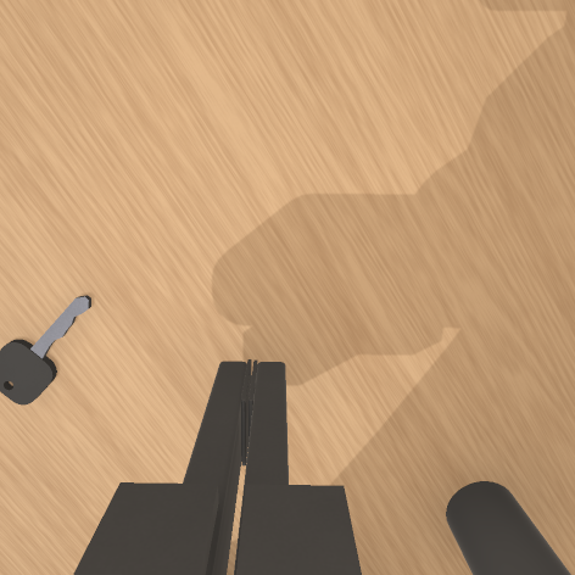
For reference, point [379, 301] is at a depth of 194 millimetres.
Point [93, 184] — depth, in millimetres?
around 178 millimetres

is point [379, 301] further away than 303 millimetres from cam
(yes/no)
no

